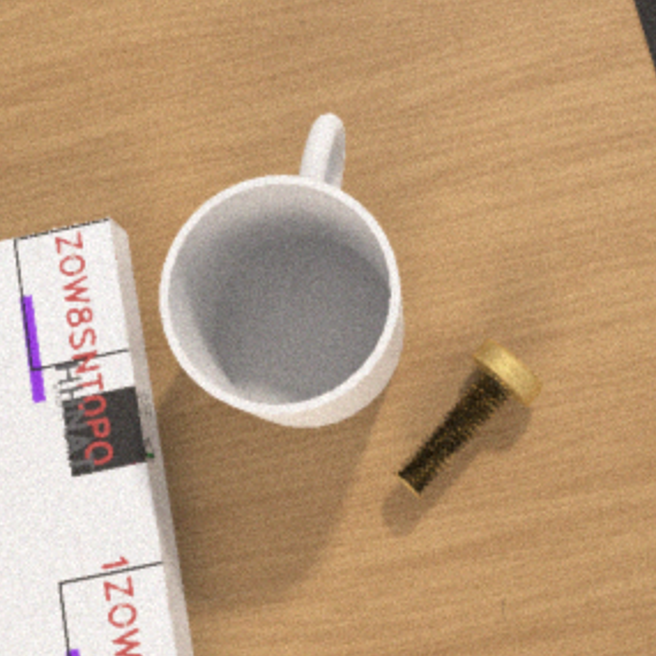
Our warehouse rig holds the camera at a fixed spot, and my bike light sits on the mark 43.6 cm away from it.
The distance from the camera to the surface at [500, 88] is 46.9 cm.
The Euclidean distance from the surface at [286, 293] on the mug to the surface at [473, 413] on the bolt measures 9.5 cm.
